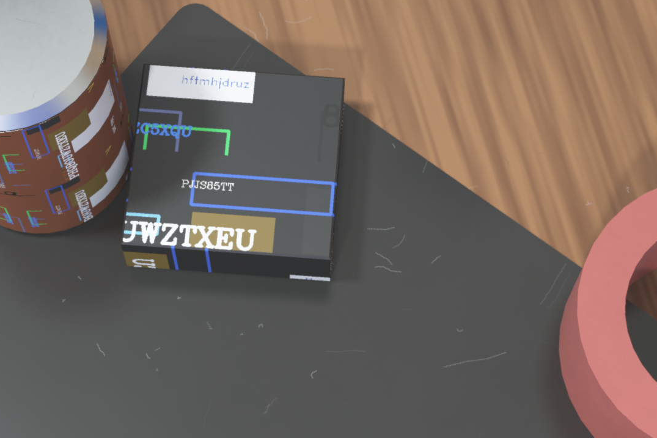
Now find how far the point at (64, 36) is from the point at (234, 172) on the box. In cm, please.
10.2 centimeters

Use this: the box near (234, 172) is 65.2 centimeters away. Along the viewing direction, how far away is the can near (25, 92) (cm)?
57.3 centimeters

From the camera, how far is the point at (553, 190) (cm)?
68 centimeters

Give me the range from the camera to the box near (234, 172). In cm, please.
65.2 centimeters

